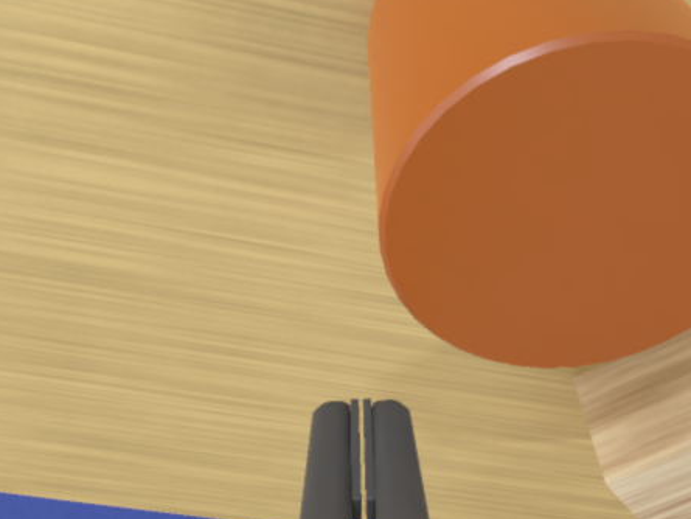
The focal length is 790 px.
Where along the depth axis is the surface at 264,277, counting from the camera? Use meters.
approx. 0.19 m
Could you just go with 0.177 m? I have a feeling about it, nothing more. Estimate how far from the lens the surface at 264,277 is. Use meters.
approx. 0.19 m
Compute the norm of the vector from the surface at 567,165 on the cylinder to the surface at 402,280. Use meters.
approx. 0.027 m
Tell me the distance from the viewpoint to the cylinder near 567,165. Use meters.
approx. 0.099 m
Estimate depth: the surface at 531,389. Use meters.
approx. 0.214 m
